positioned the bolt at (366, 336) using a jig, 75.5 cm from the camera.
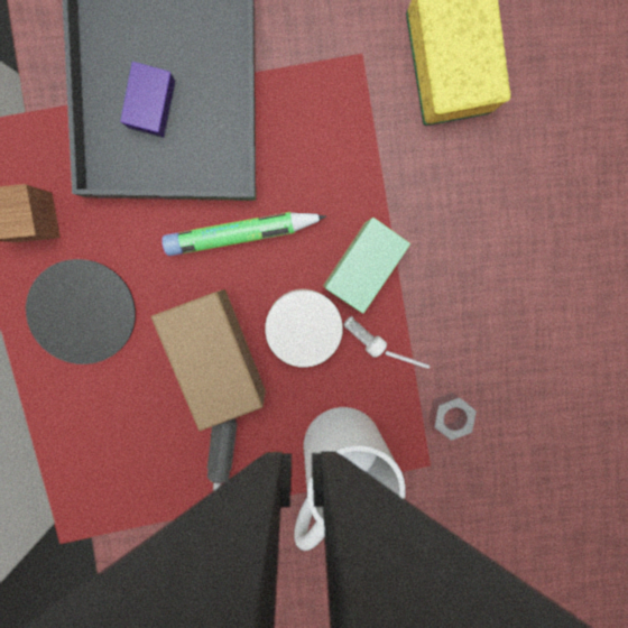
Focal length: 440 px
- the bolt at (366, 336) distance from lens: 75.5 cm
